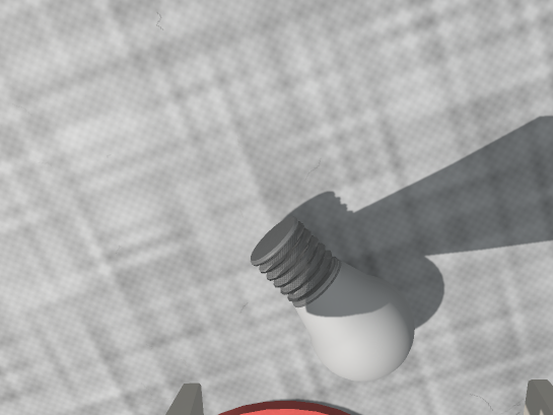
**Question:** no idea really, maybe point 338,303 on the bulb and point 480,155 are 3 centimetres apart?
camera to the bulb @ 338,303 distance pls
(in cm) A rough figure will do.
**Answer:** 16 centimetres

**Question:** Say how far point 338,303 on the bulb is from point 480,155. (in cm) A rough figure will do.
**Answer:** 6 centimetres

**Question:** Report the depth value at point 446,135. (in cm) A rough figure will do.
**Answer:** 17 centimetres

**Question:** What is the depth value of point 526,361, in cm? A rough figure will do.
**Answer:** 19 centimetres

